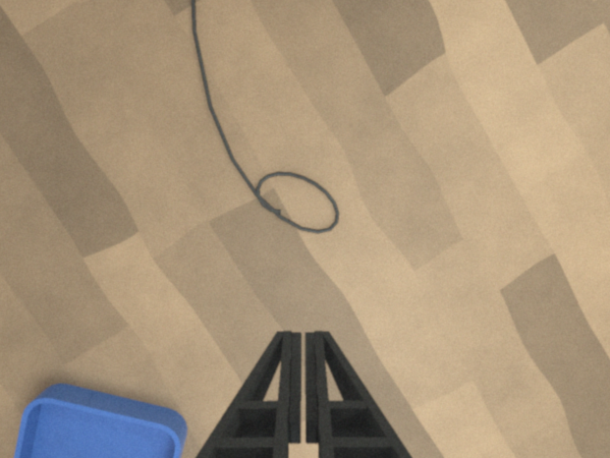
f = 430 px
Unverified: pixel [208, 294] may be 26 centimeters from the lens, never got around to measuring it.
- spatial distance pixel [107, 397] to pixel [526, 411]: 33 centimeters
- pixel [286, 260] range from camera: 33 centimeters
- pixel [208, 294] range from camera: 33 centimeters
